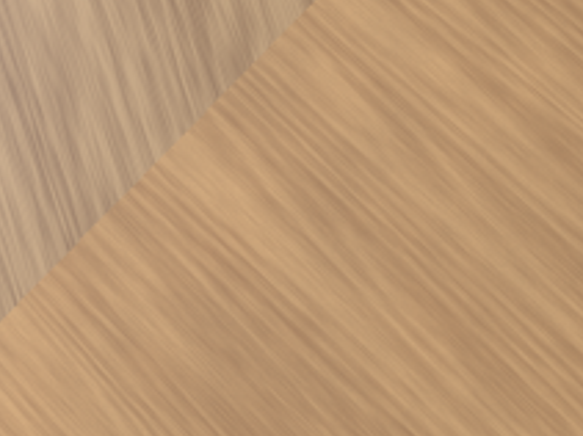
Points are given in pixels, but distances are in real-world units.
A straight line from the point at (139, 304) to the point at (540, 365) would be 9.1 cm long.
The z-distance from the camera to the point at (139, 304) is 22.1 cm.
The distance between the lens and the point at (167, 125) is 22.6 cm.
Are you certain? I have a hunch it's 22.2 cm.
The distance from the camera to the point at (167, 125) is 22.6 cm.
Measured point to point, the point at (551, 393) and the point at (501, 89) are 6.8 cm apart.
